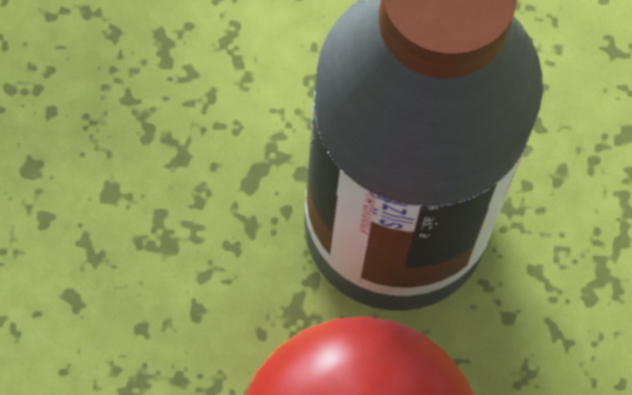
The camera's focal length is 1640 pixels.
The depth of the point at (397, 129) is 39.3 centimetres.
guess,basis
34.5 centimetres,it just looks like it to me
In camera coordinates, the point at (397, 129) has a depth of 39.3 centimetres.
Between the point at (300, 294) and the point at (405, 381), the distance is 7.9 centimetres.
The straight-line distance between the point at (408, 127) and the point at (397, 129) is 0.3 centimetres.
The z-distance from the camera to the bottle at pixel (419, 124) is 39 centimetres.
